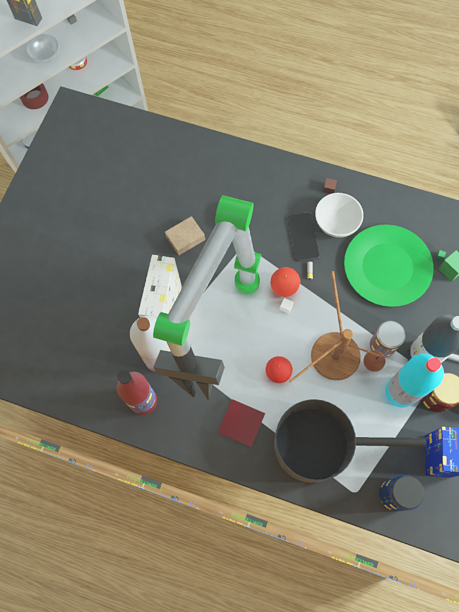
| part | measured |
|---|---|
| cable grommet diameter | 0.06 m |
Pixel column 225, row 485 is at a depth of 2.51 m.
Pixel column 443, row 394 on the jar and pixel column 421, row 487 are 0.25 m apart.
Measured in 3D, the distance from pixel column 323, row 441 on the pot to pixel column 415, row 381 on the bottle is 0.33 m.
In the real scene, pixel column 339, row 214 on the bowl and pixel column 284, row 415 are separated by 0.65 m, point to point.
